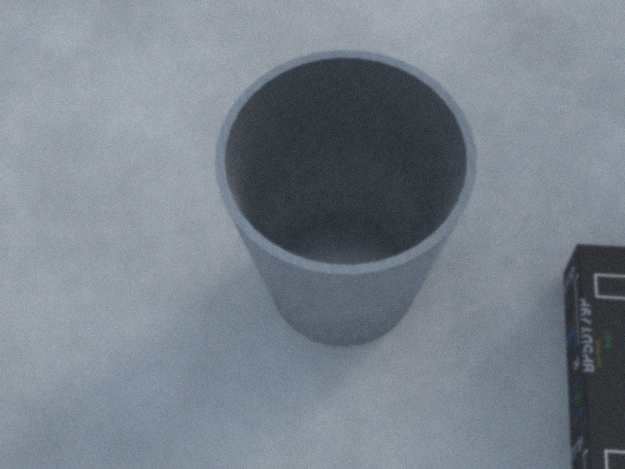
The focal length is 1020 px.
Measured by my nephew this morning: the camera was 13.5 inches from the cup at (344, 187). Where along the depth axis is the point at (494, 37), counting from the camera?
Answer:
The depth is 15.6 inches.
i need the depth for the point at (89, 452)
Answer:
12.7 inches.
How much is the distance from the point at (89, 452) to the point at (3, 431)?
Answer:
I get 1.2 inches.
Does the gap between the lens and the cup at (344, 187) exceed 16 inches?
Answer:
no
